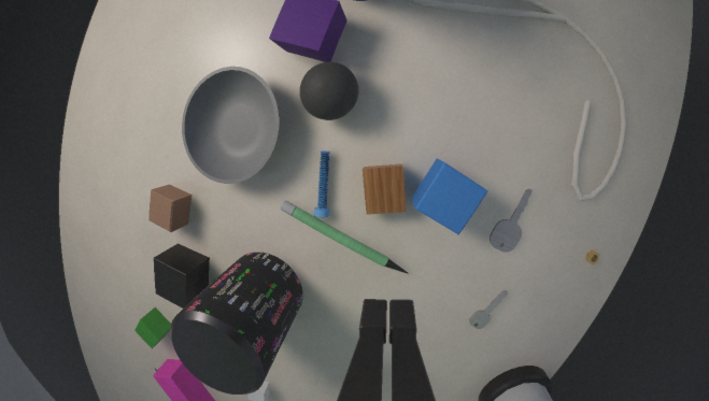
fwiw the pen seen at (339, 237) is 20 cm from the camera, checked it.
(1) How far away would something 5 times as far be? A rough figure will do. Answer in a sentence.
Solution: That comes to 100 cm.
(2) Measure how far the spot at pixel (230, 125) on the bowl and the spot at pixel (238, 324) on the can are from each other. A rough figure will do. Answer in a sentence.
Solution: I get 13 cm.
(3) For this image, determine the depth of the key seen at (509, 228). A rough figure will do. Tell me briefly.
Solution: Depth: 19 cm.
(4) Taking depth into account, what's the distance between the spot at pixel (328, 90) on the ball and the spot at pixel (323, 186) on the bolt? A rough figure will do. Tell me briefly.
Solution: 6 cm
